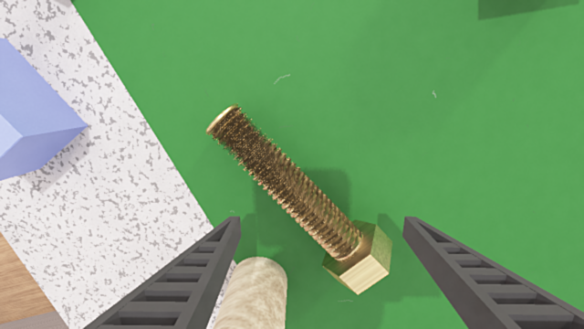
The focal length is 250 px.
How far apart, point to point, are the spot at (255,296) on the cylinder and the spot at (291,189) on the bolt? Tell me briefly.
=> Close to 5.7 centimeters.
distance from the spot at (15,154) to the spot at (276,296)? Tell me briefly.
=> About 13.4 centimeters apart.
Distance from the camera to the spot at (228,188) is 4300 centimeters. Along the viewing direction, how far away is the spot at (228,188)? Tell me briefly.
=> Roughly 13.7 centimeters. The 4300 centimeters figure must have the wrong number or unit.
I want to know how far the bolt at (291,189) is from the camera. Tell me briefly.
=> About 11.1 centimeters.
